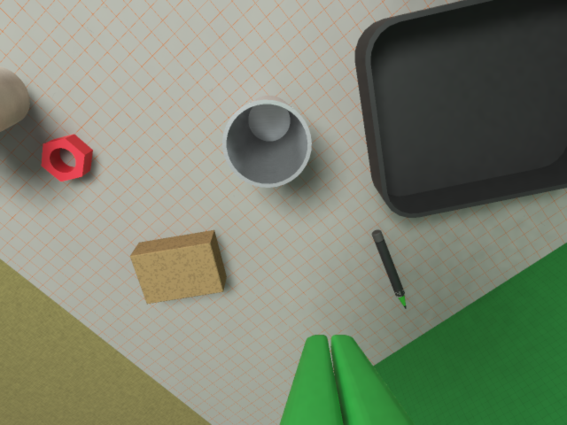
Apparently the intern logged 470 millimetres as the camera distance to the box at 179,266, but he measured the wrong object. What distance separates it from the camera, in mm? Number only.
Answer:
436
